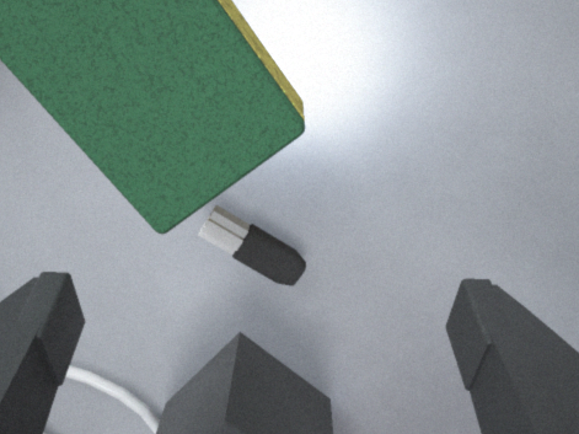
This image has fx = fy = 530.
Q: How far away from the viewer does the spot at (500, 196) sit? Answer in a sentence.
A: The camera is separated from the spot at (500, 196) by 7.7 in.
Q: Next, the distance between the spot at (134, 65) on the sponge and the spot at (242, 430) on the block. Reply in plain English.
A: Straight-line distance, the spot at (134, 65) on the sponge to the spot at (242, 430) on the block: 4.7 in.
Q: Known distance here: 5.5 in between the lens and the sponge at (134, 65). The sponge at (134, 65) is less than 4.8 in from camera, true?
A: no
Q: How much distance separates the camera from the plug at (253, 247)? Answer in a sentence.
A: The z-distance from the camera to the plug at (253, 247) is 7.5 in.
